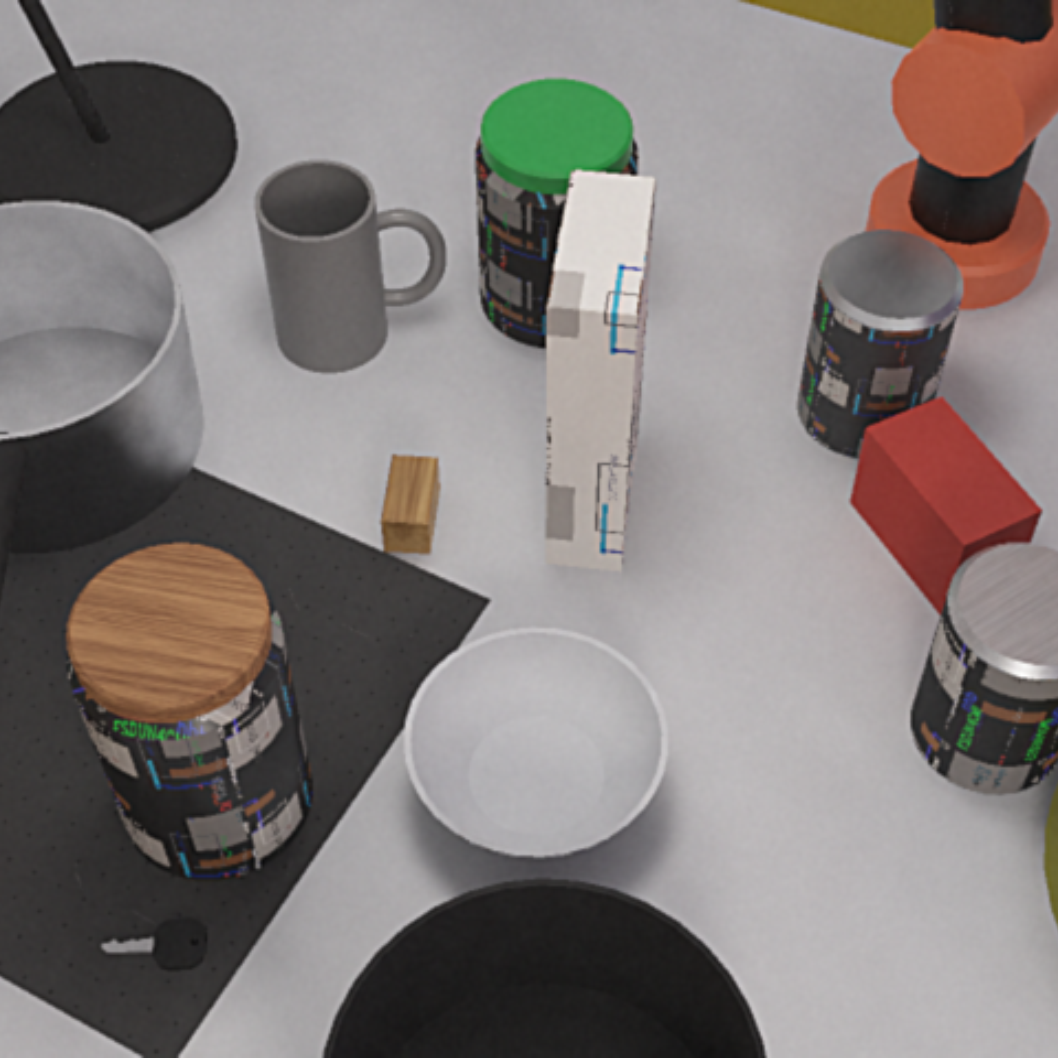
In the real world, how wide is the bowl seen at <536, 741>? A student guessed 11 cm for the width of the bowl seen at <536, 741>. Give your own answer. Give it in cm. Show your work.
Distance ≈ 81.6 cm
Edge pixels: (404, 743), (666, 743)
Size in the image = 666 - 404 = 262 px
Focal length ≈ 1760 px
True size = distance × size in the image / focal length = 81.6 × 262 / 1760 = 12.1 cm
